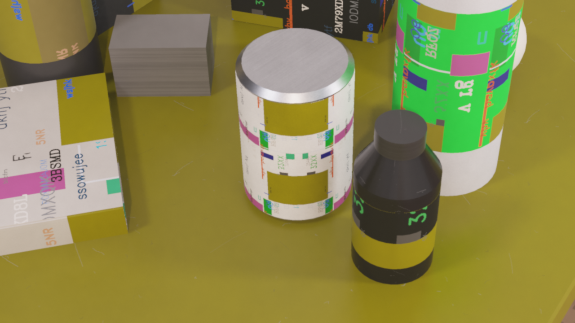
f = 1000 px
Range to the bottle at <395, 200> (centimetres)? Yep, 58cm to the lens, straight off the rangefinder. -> 58
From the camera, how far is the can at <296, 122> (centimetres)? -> 60.8
